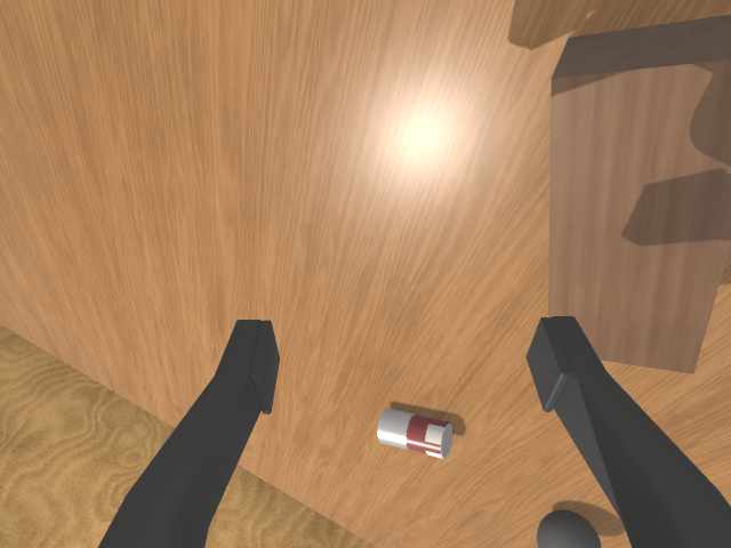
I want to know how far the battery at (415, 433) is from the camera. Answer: 324 mm
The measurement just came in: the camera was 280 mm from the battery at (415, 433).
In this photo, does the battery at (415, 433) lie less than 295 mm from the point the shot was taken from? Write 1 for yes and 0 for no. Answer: 1
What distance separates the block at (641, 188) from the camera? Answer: 117 mm
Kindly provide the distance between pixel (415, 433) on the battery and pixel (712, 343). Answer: 163 mm
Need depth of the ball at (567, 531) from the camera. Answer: 271 mm
